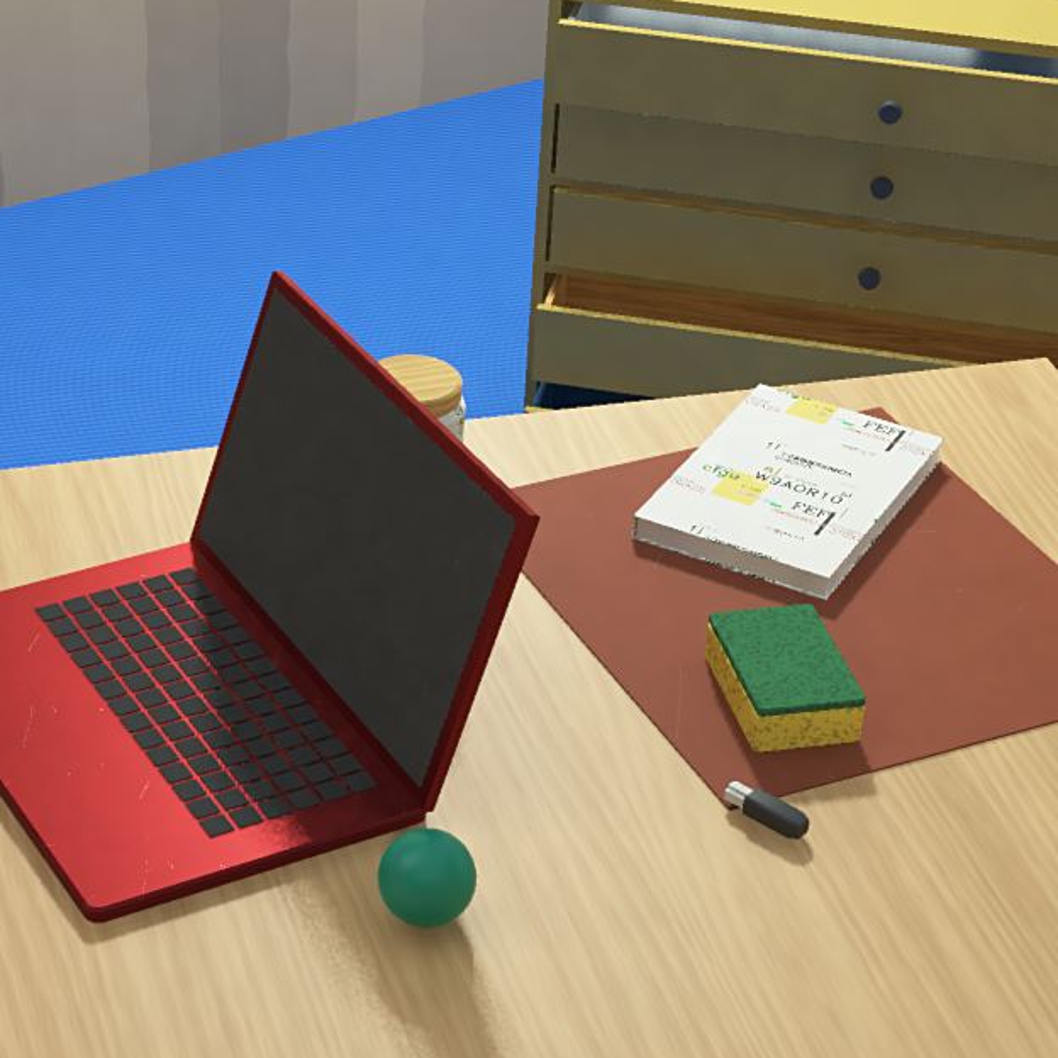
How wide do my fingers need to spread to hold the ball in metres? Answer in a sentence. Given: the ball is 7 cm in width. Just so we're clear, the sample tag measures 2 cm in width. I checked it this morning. The true width of the ball is 0.07 metres.
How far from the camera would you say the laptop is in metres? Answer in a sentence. In camera coordinates, the laptop has a depth of 2.49 metres.
